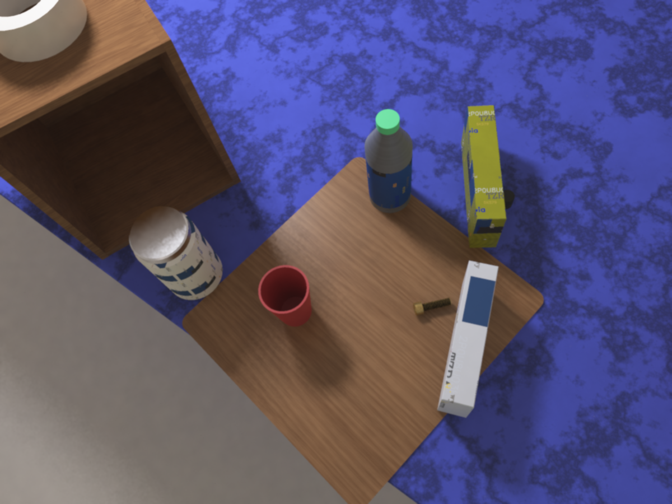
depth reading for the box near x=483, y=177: 781 mm.
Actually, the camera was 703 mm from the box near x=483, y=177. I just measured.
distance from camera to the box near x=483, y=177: 703 mm.
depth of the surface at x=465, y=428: 668 mm.
